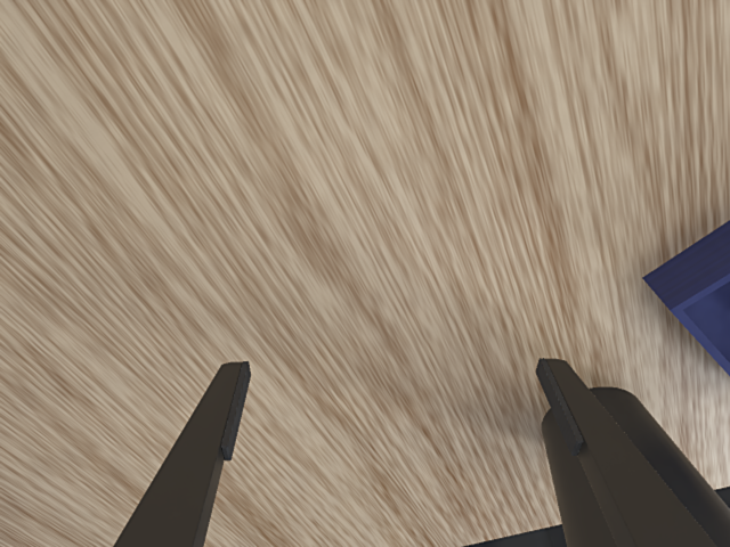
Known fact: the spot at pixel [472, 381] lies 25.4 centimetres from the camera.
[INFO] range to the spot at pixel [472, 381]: 25.4 centimetres
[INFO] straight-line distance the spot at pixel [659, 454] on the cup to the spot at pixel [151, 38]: 26.6 centimetres
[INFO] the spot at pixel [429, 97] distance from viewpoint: 17.2 centimetres
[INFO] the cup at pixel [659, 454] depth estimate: 21.7 centimetres
